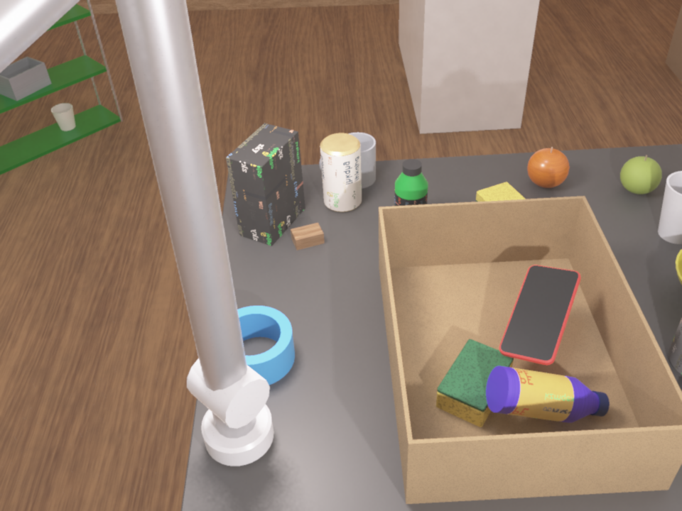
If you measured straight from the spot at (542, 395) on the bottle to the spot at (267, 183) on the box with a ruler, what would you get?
512 millimeters
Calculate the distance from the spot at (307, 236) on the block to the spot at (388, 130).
1556 millimeters
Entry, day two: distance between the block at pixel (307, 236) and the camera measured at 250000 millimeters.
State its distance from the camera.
Roughly 1134 millimeters. The 250000 millimeters figure must have the wrong number or unit.
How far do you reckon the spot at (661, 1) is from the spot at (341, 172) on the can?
2917 millimeters
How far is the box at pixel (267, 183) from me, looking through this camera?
1081 millimeters
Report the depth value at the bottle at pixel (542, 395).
823 millimeters
